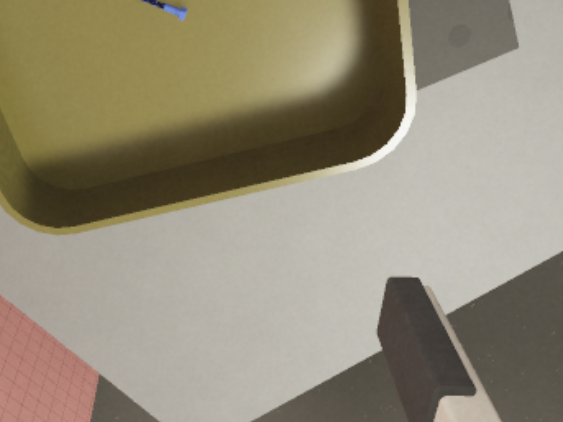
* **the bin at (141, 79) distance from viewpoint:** 0.445 metres
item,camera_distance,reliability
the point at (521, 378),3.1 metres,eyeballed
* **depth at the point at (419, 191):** 0.531 metres
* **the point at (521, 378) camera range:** 1.63 metres
